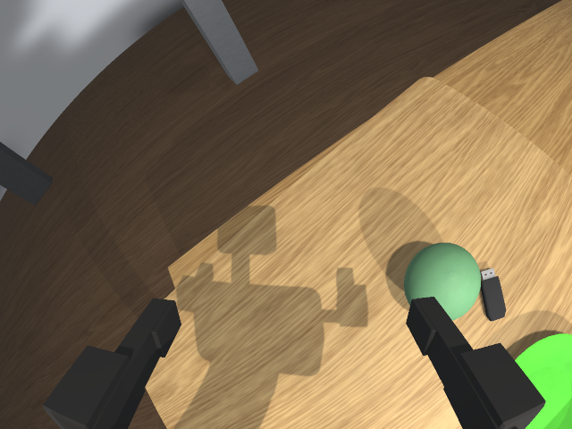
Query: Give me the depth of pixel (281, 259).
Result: ~29.1 cm
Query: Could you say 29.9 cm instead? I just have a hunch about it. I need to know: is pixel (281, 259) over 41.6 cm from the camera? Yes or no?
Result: No
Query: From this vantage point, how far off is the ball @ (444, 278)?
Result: ~17.2 cm
